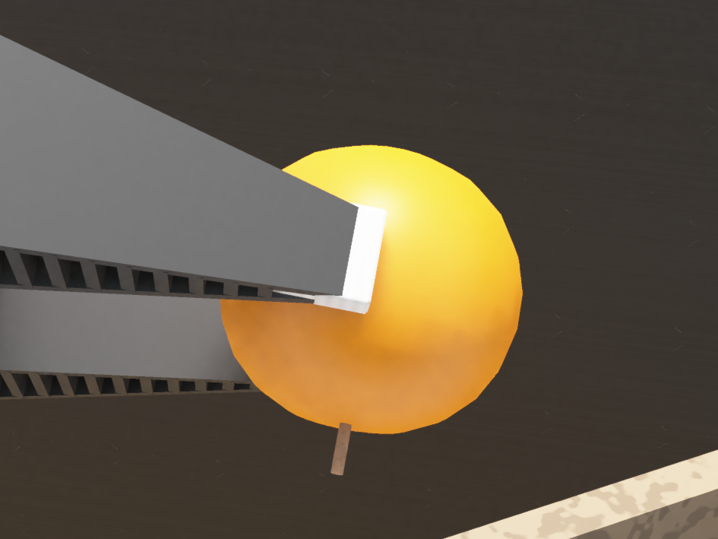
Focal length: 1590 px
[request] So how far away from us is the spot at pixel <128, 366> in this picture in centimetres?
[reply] ~35.3 cm
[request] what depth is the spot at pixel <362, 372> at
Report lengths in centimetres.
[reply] ~30.3 cm
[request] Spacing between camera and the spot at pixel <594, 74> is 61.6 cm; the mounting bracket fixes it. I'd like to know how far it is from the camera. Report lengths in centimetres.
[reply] 61.6 cm
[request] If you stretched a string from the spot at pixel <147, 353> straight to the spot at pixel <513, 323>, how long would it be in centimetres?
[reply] ~8.6 cm
